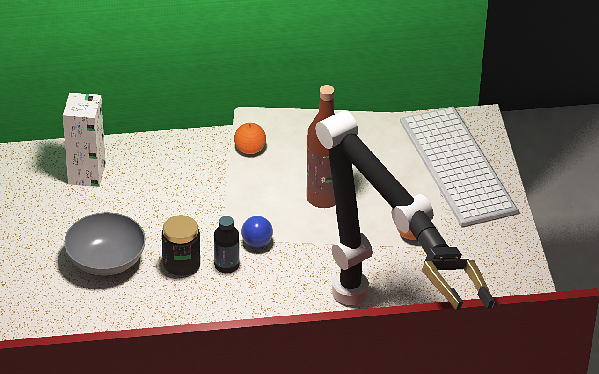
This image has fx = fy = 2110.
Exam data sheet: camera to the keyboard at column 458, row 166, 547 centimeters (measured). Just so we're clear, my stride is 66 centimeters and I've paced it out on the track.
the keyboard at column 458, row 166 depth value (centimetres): 547
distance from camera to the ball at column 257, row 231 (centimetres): 521
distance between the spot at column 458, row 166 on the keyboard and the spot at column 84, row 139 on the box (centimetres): 97
